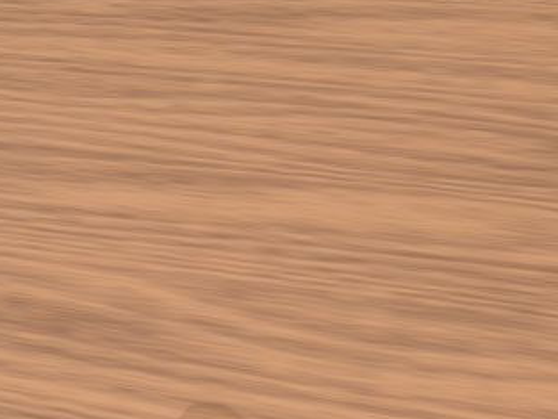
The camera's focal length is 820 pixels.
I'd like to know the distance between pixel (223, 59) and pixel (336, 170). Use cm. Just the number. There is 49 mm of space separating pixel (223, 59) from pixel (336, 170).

4.9

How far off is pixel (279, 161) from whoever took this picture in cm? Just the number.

21.5

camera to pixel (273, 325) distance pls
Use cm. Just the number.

19.2

